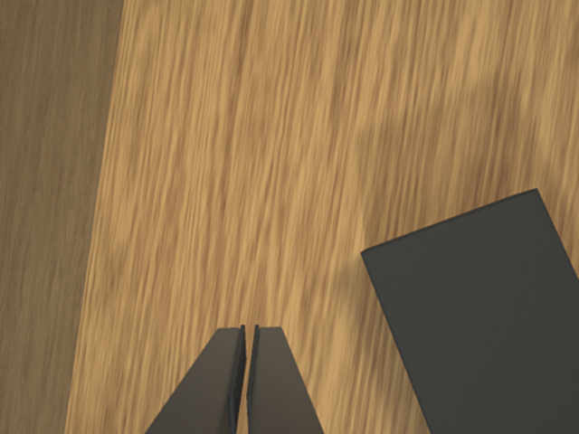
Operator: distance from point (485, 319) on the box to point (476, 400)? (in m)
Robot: 0.031 meters
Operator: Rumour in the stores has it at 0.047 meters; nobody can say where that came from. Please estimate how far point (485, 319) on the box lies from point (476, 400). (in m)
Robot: 0.031 meters
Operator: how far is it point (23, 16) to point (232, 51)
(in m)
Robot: 1.298 meters
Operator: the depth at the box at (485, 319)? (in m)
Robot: 0.156 meters
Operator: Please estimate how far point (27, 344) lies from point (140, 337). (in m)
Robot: 1.152 meters
